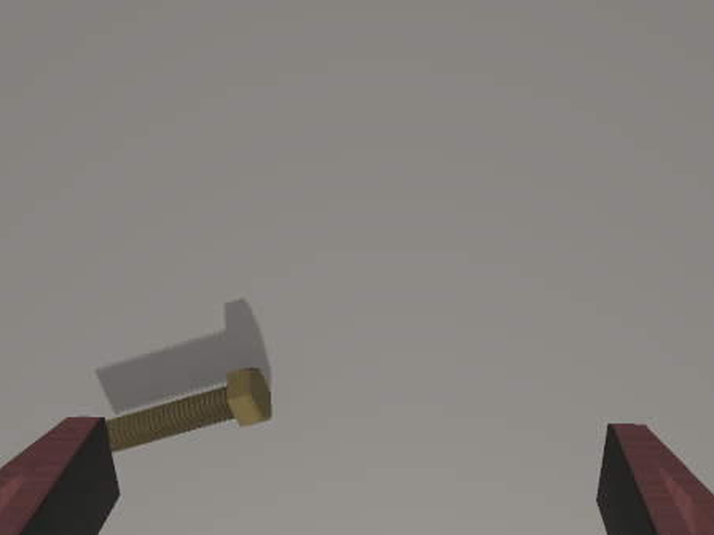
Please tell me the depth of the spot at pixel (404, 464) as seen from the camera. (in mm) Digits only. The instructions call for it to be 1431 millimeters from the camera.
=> 226
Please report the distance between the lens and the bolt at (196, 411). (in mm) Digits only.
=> 211
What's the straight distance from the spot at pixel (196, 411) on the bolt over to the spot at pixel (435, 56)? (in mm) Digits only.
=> 115
